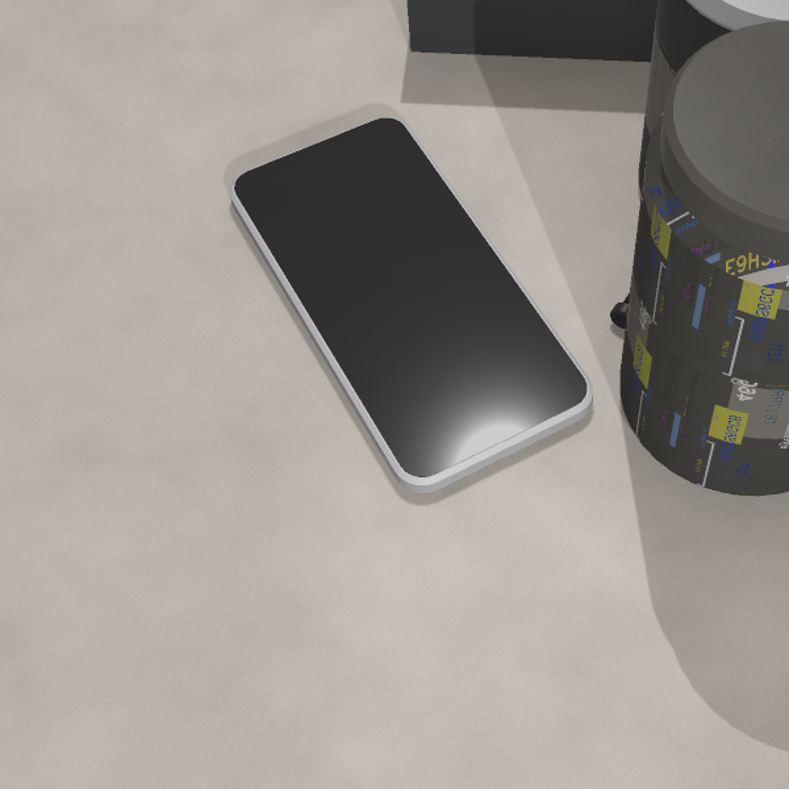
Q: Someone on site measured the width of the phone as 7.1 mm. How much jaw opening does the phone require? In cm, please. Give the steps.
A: 7.1 mm can't be right, so I'll go by the picture.
Distance from the camera ≈ 47.2 cm
Edges: (320, 350), (494, 246)
Size in pixels = √((494 − 320)² + (350 − 246)²) = 203 px
Focal length ≈ 1400 px
Actual size = distance from the camera × size in pixels ÷ focal length = 47.2 × 203 ÷ 1400 = 6.8 cm
